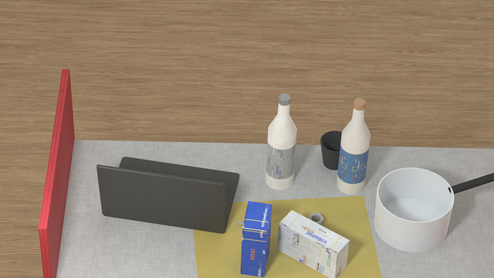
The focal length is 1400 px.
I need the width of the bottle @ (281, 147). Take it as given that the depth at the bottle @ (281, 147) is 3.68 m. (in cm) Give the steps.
Distance ≈ 368.0 cm (given)
Edges: (267, 140), (296, 142)
Apparent span = √((296 − 267)² + (142 − 140)²) = 29 px
Physical span = distance × apparent span ÷ focal length = 368.0 × 29 ÷ 1400 = 7.6 cm
